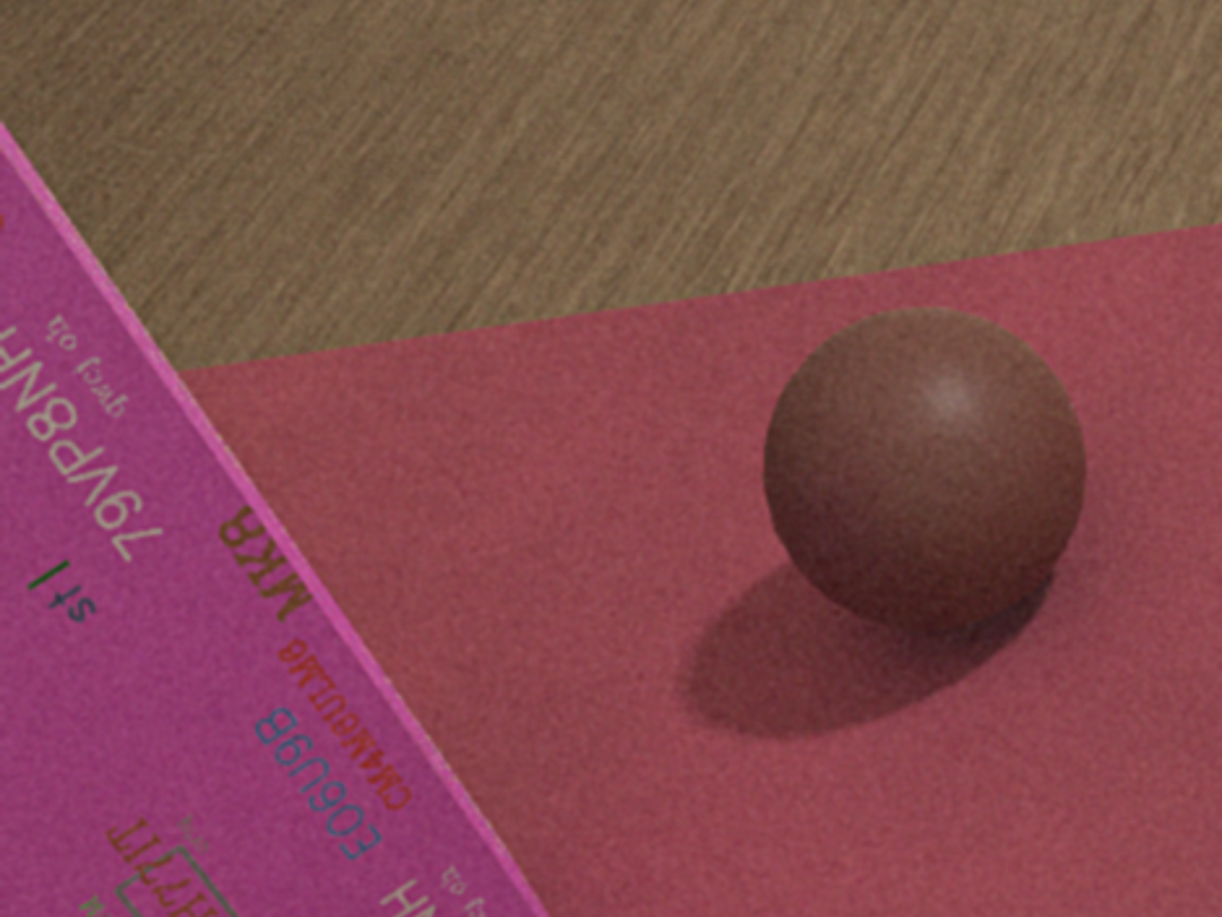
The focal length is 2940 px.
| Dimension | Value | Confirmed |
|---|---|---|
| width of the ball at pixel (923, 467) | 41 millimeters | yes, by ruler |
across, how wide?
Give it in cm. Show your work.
True size = 4.1 cm (your figure)
So the width is 4.1 cm.
